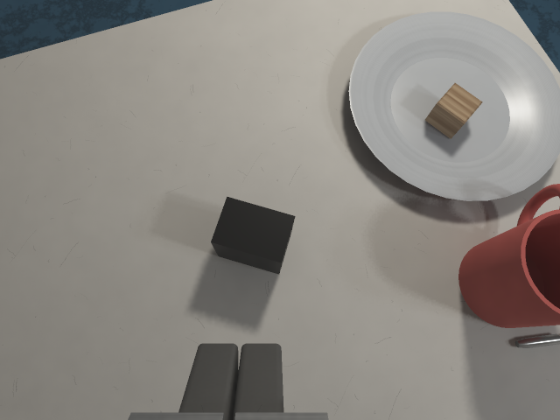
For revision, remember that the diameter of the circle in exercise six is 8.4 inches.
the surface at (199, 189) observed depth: 15.1 inches
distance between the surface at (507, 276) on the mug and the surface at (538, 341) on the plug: 3.8 inches
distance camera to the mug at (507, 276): 11.5 inches
